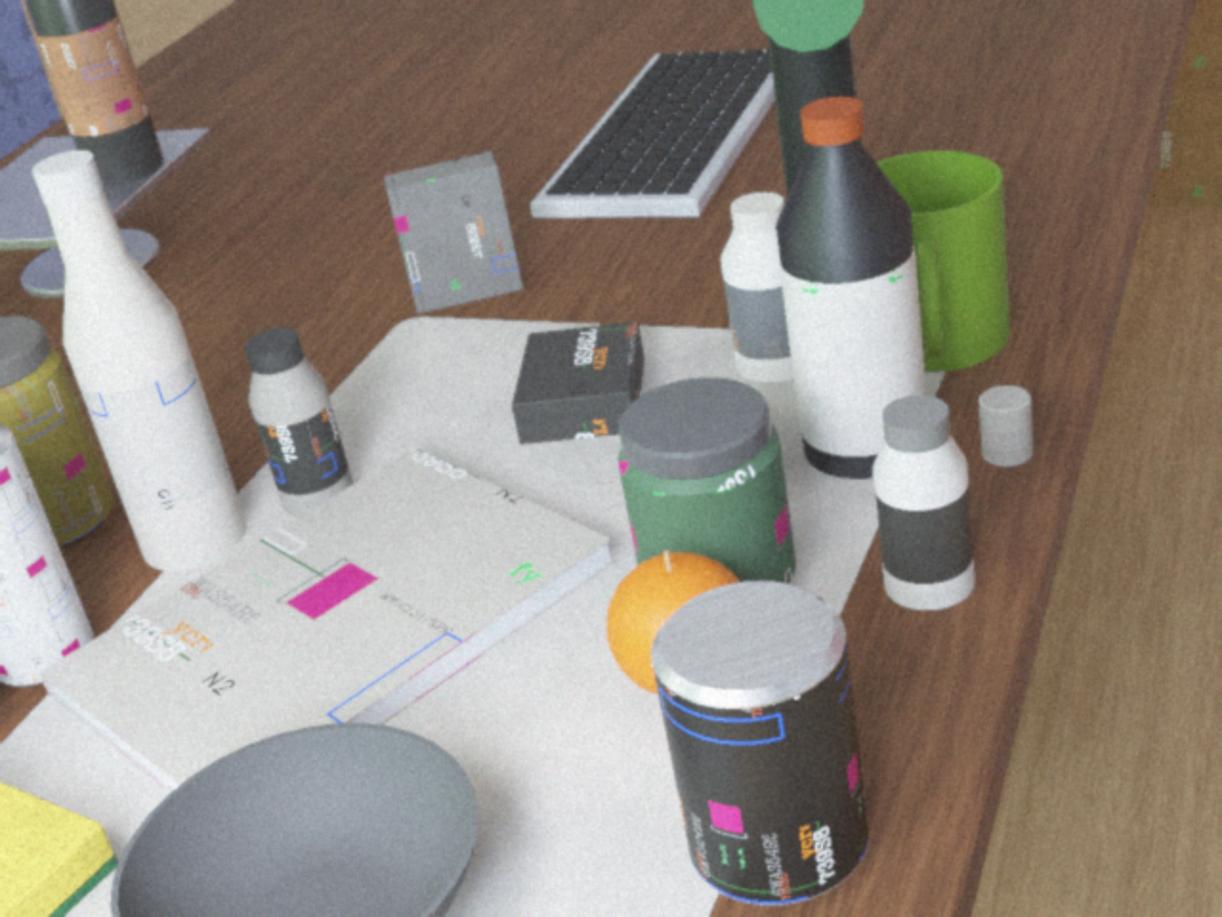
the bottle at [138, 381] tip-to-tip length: 0.234 m
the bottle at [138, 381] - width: 0.059 m
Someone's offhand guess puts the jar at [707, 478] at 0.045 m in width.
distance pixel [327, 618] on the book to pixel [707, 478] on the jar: 0.214 m
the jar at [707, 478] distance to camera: 0.805 m
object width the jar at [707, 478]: 0.076 m
